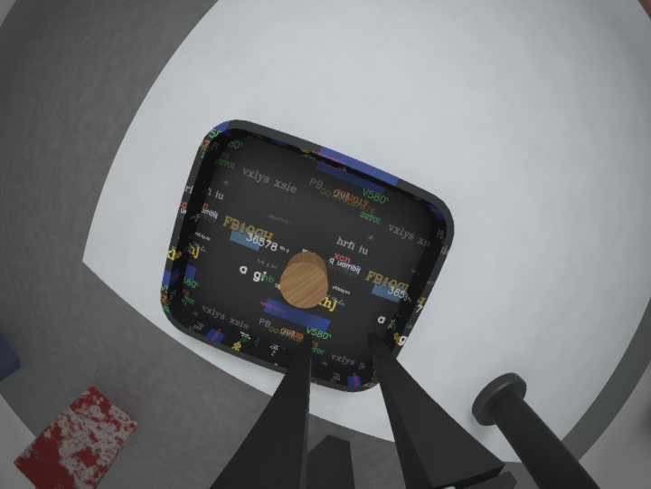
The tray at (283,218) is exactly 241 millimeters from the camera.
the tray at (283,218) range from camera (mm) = 241
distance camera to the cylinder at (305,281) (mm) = 205
